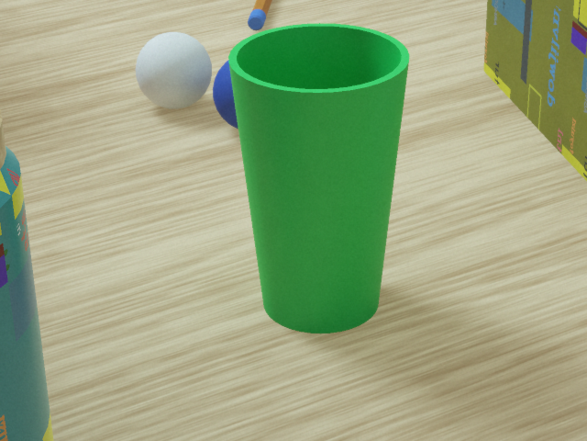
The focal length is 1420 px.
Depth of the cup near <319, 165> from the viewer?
~514 millimeters
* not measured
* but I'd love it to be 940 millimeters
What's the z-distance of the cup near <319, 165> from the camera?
~514 millimeters
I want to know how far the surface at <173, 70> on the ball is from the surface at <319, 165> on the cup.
~226 millimeters
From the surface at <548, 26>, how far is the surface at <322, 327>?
~219 millimeters
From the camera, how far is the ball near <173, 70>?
~722 millimeters
